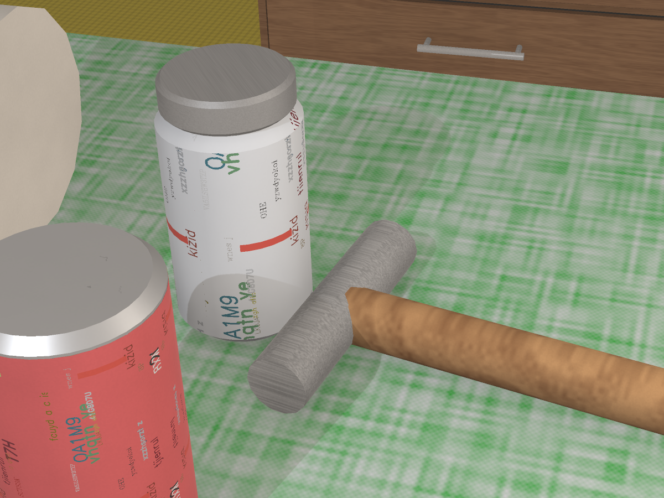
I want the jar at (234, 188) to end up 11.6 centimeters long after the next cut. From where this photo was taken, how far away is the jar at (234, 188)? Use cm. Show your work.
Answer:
True span ≈ 12.6 cm
Edges: (225, 43), (240, 341)
Span in the image = √((240 − 225)² + (341 − 43)²) = 298 px
Focal length ≈ 1200 px
Distance = focal length × true span ÷ span in the image = 1200 × 12.6 ÷ 298 = 50.7 cm
